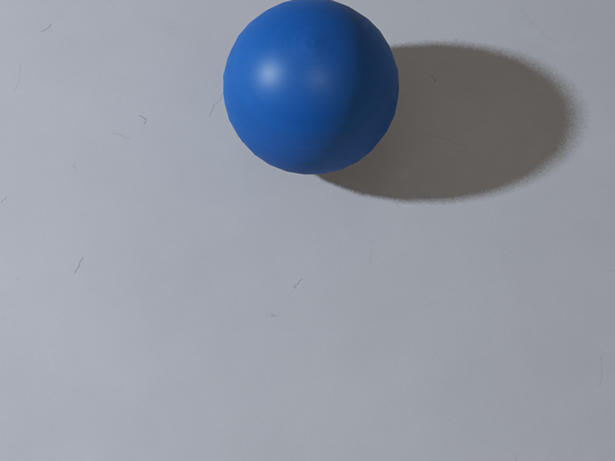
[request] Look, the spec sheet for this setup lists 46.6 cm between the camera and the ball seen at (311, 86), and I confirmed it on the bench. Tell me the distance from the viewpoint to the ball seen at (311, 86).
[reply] 46.6 cm
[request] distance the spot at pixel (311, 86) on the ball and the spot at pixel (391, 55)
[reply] 3.1 cm
